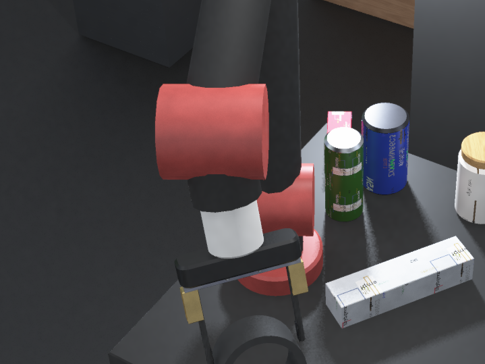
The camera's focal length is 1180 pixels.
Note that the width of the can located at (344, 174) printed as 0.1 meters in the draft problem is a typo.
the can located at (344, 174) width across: 0.05 meters.
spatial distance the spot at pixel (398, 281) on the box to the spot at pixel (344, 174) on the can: 0.17 meters.
